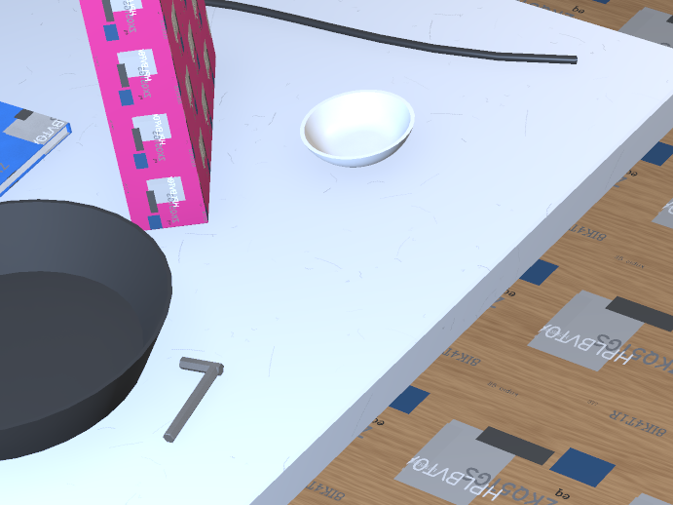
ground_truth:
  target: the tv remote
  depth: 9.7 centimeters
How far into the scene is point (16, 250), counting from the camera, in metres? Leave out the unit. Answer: 2.41
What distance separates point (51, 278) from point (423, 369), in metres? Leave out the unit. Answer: 0.27
